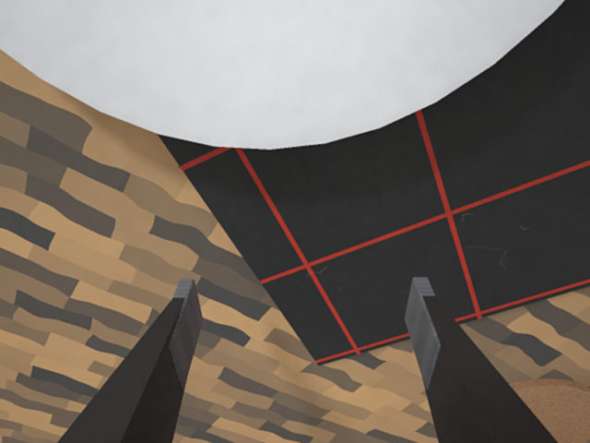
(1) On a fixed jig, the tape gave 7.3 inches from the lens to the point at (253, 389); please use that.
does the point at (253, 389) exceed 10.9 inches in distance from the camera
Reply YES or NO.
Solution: NO.
